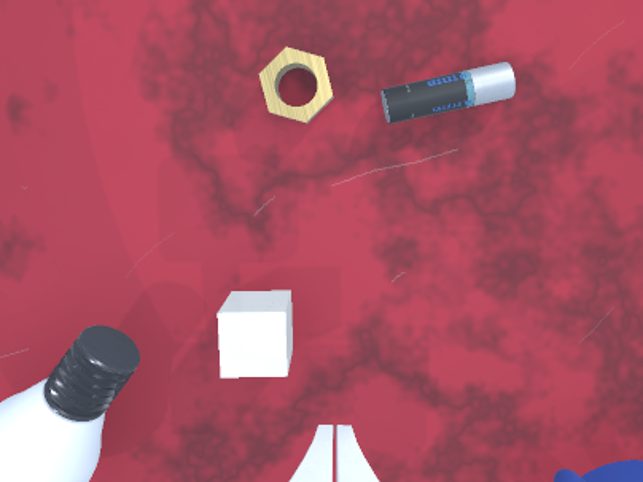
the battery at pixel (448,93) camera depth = 181 mm
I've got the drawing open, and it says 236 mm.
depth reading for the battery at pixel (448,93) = 236 mm
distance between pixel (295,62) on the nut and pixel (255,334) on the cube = 137 mm
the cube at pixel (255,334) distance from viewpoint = 250 mm
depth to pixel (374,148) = 261 mm
